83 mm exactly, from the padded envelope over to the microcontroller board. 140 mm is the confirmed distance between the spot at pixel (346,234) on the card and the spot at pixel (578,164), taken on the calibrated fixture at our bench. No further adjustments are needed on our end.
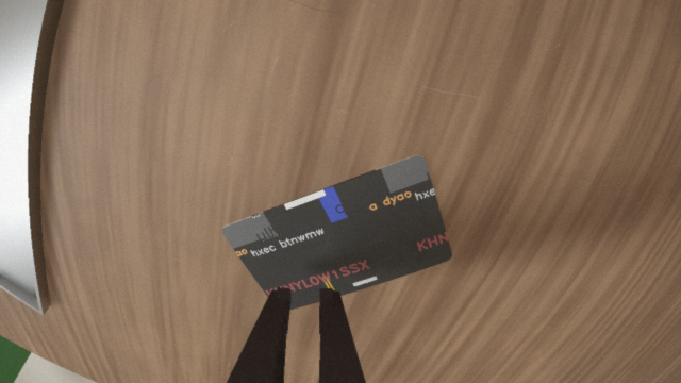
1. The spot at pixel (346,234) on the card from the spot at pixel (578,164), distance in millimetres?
140
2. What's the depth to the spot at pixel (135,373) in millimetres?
267
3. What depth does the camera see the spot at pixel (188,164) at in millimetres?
167
